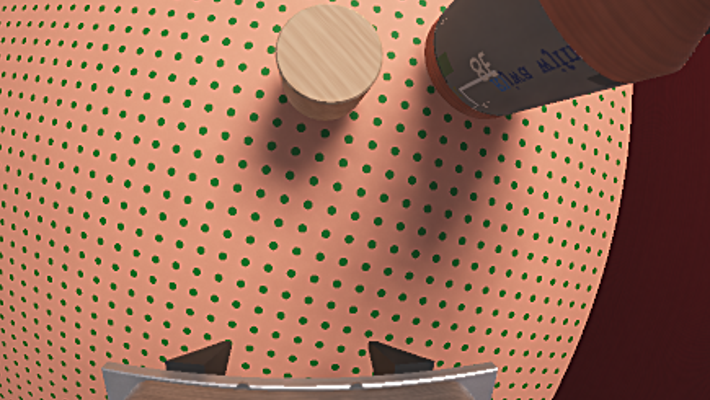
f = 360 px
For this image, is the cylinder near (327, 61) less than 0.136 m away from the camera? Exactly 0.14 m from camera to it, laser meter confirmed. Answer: No.
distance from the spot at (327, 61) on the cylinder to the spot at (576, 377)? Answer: 0.694 m.
